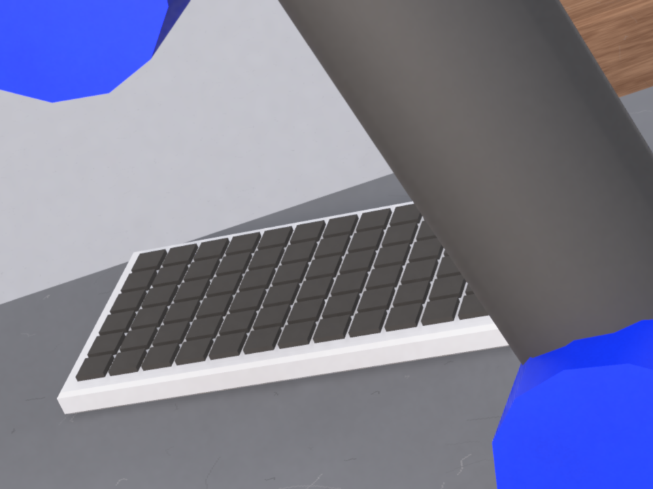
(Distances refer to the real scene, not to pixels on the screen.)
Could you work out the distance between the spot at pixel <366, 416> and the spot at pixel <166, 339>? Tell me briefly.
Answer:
About 0.14 metres.
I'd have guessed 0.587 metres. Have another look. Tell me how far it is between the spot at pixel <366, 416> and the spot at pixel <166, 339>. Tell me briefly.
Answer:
Somewhere around 0.14 metres.
